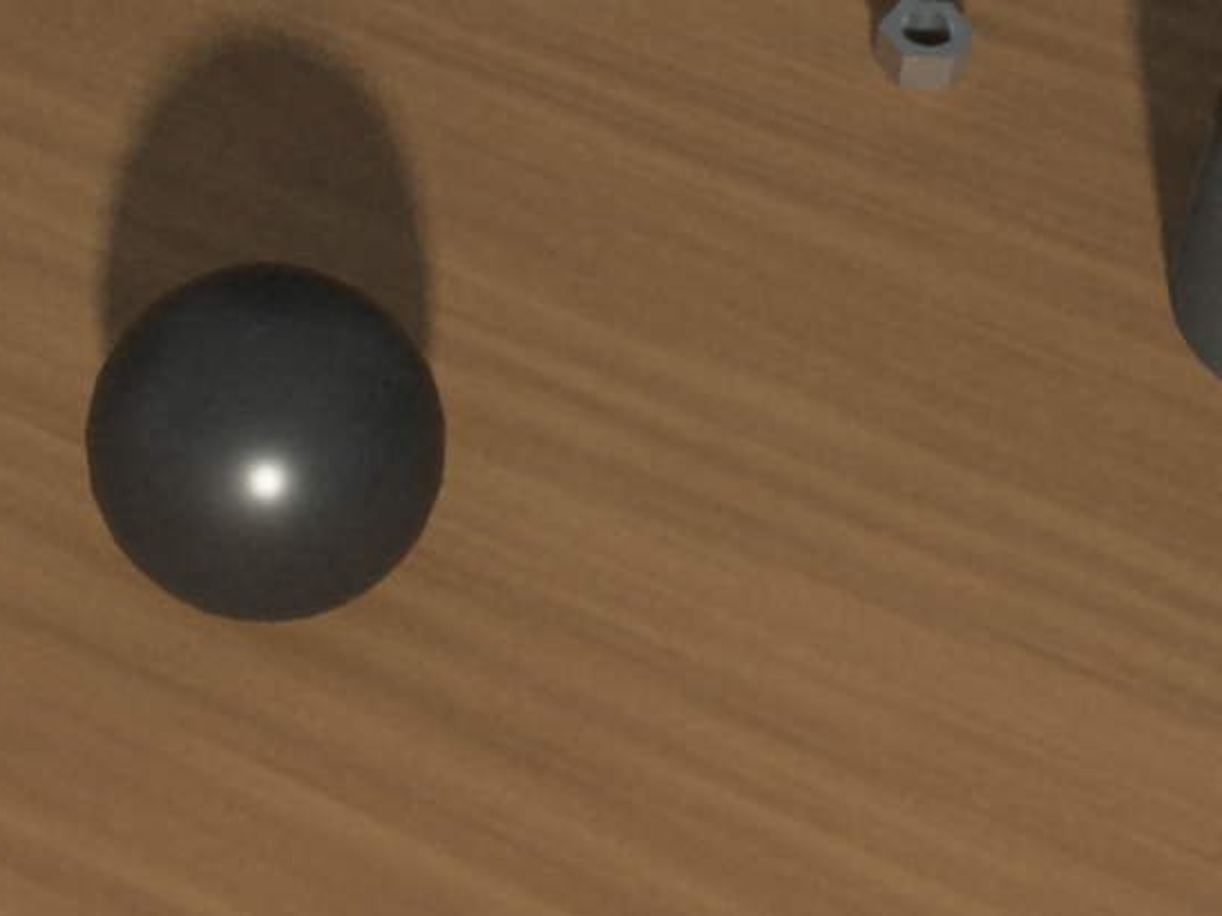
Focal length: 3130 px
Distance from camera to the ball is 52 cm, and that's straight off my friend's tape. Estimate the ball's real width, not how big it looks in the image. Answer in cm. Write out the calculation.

Distance from the camera ≈ 52.0 cm (as stated)
Edge pixels: (137, 315), (392, 569)
Span in the image = √((392 - 137)² + (569 - 315)²) = 360 px
Real span = distance from the camera · span in the image / focal length = 52.0 · 360 / 3130 = 6.0 cm
